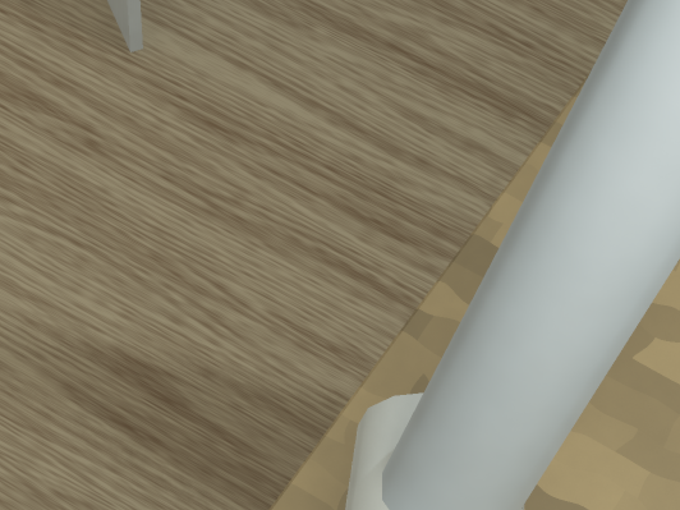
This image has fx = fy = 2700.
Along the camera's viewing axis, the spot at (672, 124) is 1024 millimeters out.
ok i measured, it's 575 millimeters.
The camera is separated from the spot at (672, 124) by 575 millimeters.
